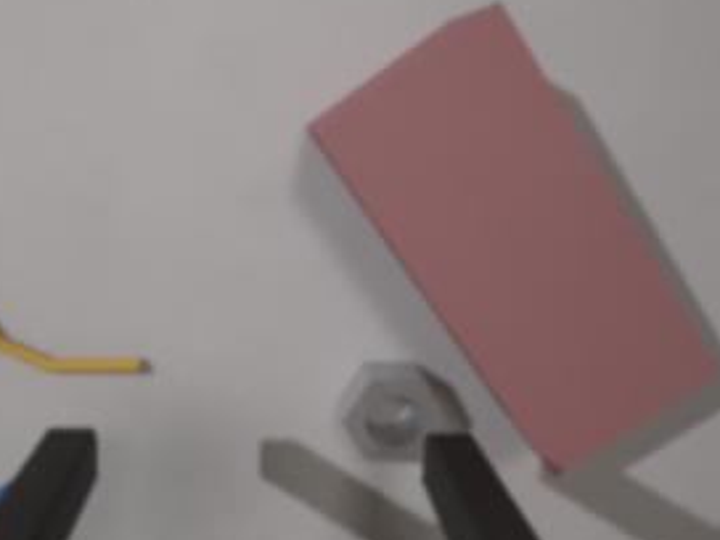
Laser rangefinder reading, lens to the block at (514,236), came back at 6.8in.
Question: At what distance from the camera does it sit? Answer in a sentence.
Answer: The answer is 6.8in.

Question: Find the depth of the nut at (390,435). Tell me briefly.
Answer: 8.8in.

